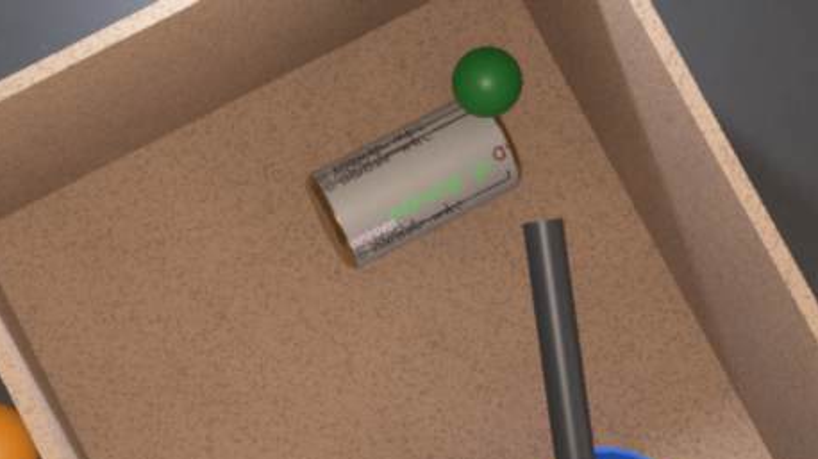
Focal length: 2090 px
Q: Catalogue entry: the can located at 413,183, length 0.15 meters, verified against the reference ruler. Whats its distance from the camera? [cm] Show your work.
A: Physical size = 15.0 cm, as given
Edges: (324, 226), (508, 131)
Size in pixels = sqrt((508 - 324)^2 + (226 - 131)^2) = 207 px
Distance from the camera = focal length * physical size / size in pixels = 2090 * 15.0 / 207 = 151.4 cm
